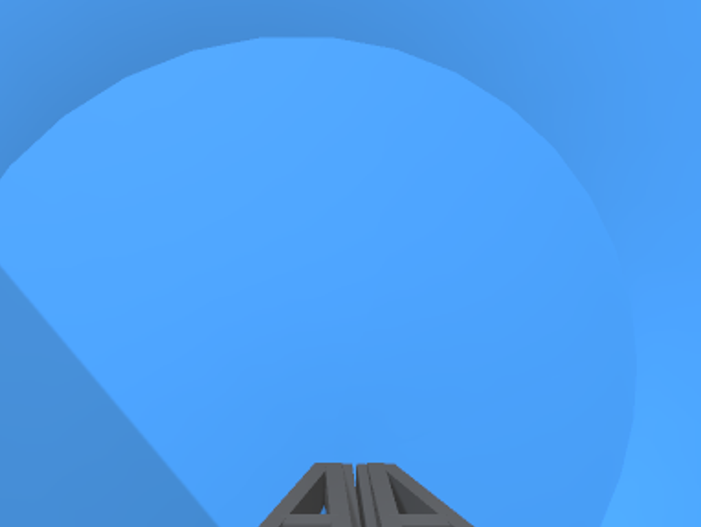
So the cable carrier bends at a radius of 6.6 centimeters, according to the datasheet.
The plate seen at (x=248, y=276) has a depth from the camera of 13.8 centimeters.
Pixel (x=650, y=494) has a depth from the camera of 16.2 centimeters.
